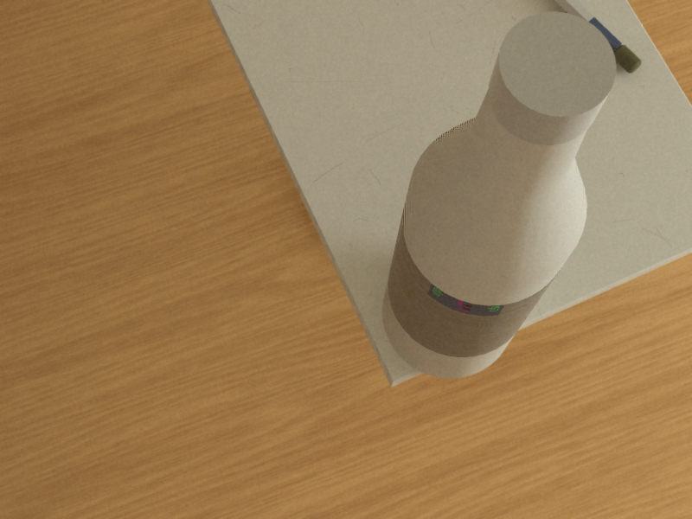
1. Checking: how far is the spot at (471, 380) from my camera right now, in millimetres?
621 millimetres
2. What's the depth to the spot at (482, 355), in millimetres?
451 millimetres
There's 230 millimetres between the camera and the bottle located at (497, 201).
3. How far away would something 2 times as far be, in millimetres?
460 millimetres
